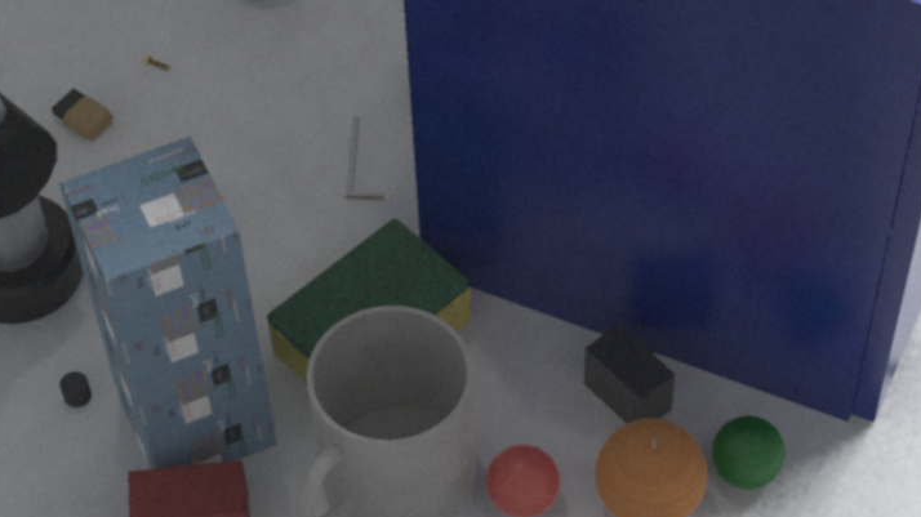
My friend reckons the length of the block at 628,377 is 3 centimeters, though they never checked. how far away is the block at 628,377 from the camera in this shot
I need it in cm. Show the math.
Real size ≈ 6.1 cm
Opposite edges: (591, 343), (666, 413)
Size in pixels = √((666 - 591)² + (413 - 343)²) = 103 px
Focal length ≈ 2360 px
Depth = focal length × real size / size in pixels = 2360 × 6.1 / 103 = 139.8 cm
